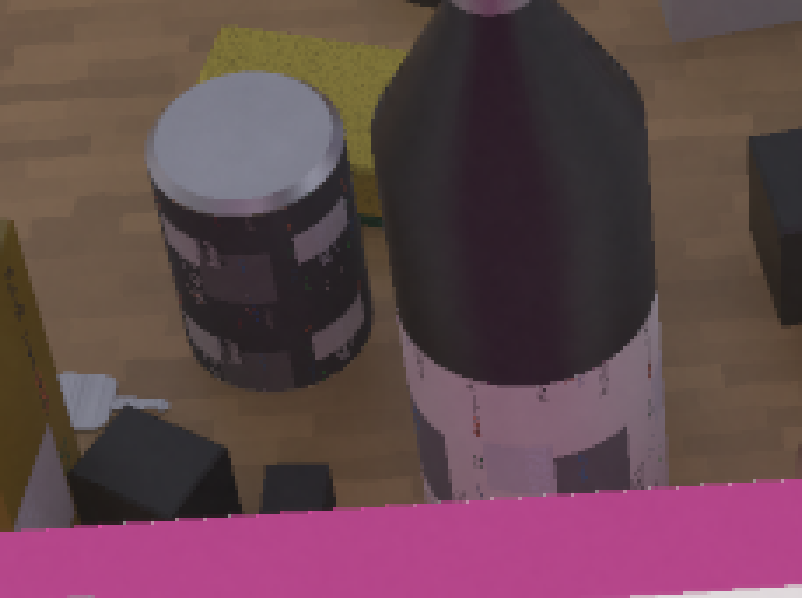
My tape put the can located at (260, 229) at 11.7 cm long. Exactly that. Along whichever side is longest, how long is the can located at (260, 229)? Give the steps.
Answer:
True size ≈ 11.7 cm (given)
So the length is 11.7 cm.
